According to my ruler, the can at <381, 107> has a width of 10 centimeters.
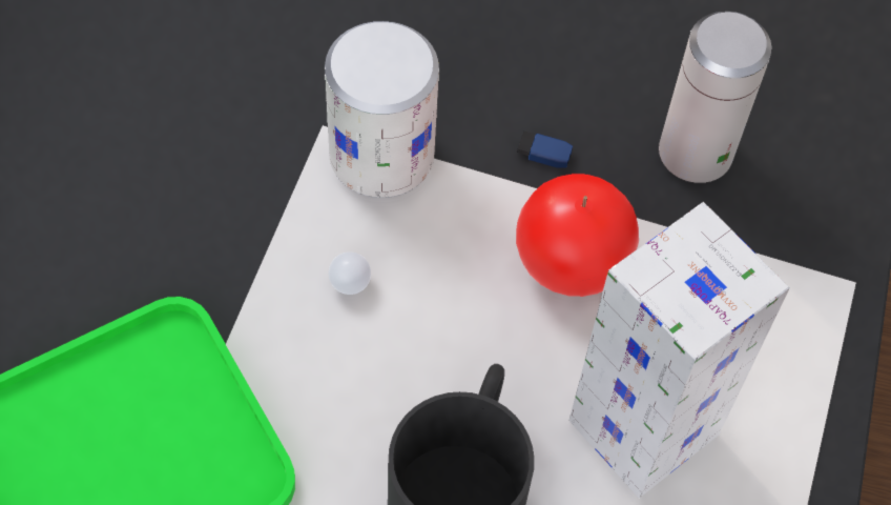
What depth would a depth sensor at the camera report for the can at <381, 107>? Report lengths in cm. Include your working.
Real span = 10.0 cm (given)
Endpoints: (327, 109), (436, 109)
Span in pixels = 436 - 327 = 109 px
Focal length ≈ 1550 px
Depth = focal length · real span / span in pixels = 1550 · 10.0 / 109 = 142.2 cm
